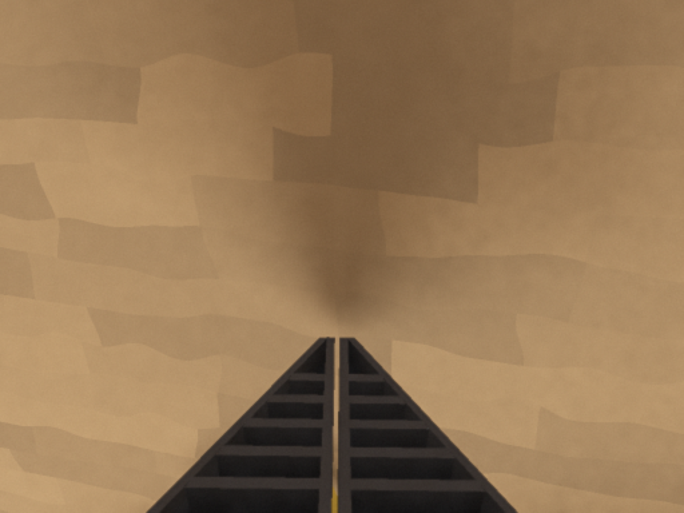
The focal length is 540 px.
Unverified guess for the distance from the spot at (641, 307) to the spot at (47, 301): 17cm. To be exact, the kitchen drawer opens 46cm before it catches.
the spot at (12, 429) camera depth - 16.5cm
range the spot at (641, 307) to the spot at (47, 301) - 13.8cm
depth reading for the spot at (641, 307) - 10.3cm
